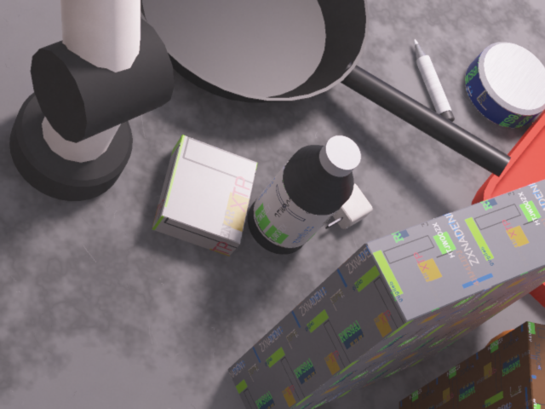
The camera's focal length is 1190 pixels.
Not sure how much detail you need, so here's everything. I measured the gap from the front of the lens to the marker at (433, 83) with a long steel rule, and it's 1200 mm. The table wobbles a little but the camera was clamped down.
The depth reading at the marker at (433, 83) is 1200 mm.
